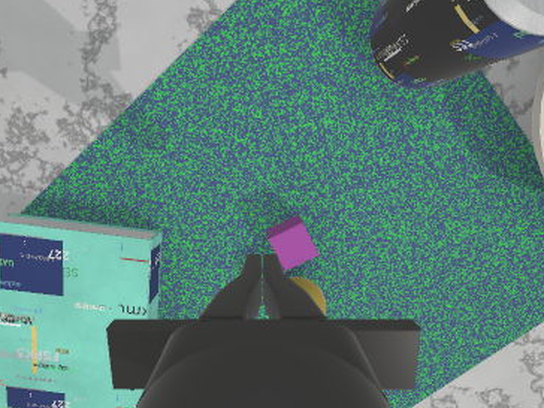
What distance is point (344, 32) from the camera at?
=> 21.4 centimeters
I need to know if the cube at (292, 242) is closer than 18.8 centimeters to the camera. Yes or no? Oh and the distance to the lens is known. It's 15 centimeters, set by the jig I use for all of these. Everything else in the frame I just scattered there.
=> Yes
